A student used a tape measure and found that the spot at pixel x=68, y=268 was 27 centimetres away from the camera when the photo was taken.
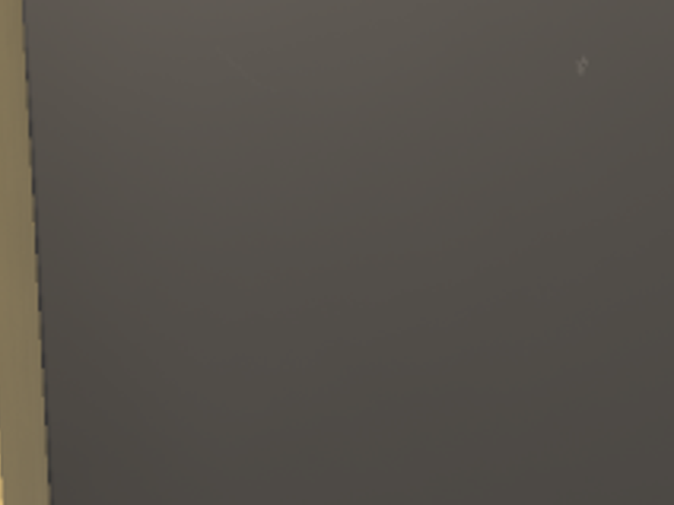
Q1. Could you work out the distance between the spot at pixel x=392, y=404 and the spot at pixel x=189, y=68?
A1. about 8.5 centimetres

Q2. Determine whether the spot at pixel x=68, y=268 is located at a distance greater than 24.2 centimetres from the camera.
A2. yes

